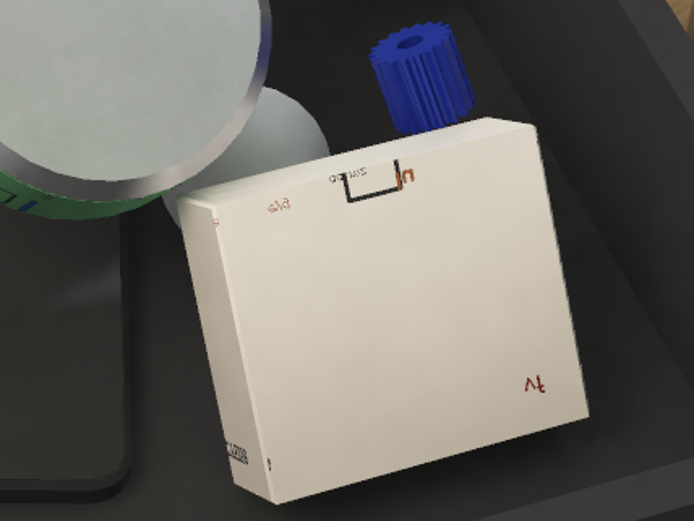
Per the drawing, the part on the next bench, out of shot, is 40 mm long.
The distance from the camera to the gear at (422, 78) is 874 mm.
